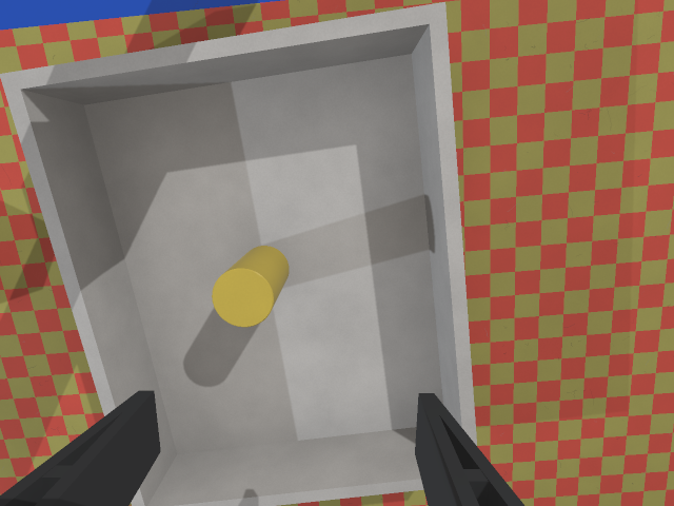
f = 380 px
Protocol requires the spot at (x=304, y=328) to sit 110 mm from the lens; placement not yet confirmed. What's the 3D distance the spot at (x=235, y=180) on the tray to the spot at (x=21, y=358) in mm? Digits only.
185
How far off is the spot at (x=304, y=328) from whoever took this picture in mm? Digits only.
234
